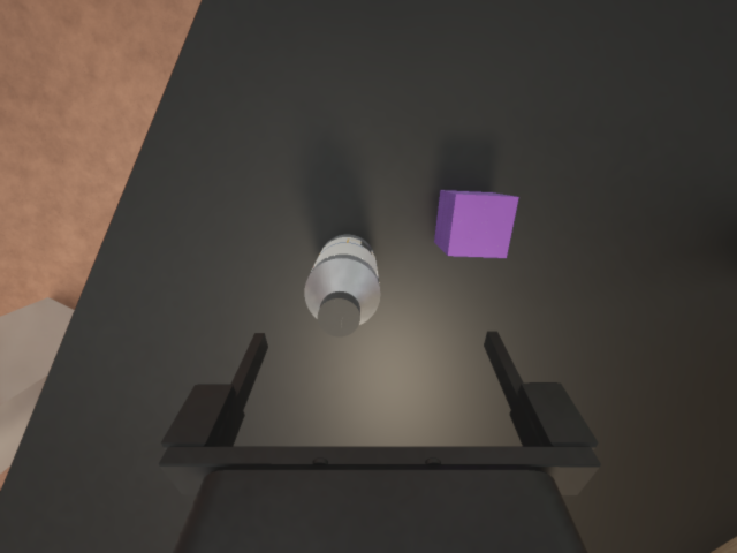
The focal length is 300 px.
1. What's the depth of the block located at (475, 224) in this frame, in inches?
10.6
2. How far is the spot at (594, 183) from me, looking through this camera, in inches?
12.4
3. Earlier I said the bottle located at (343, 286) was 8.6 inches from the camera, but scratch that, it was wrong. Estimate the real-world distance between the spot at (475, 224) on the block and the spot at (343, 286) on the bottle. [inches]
5.3
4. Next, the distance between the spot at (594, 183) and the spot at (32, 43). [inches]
64.3
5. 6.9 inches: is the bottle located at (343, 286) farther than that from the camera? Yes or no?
Yes
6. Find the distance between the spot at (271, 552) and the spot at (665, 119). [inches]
17.5
